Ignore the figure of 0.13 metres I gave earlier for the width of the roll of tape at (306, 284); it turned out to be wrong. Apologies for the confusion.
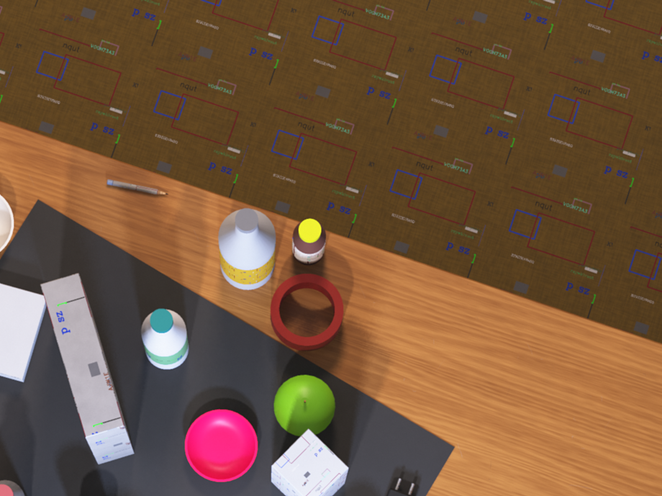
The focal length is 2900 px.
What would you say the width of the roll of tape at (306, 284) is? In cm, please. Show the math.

Distance from the camera ≈ 395.6 cm
Endpoints: (270, 312), (343, 312)
Size in pixels = 343 − 270 = 73 px
True size = distance from the camera × size in pixels / focal length = 395.6 × 73 / 2900 = 10.0 cm
